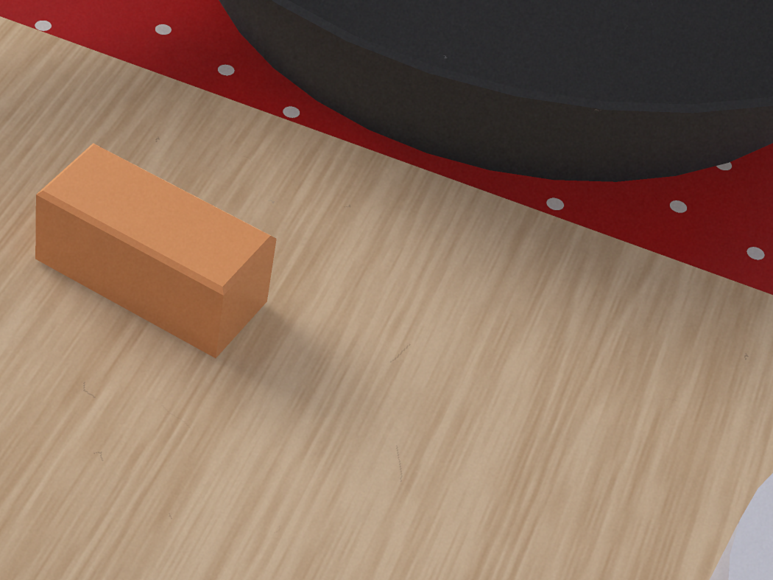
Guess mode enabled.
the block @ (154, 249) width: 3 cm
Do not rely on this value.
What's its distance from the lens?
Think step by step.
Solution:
Actual span ≈ 3.0 cm
Opposite edges: (120, 305), (183, 190)
Span in the image = √((183 − 120)² + (305 − 190)²) = 131 px
Focal length ≈ 1770 px
Depth = focal length × actual span / span in the image = 1770 × 3.0 / 131 = 40.5 cm
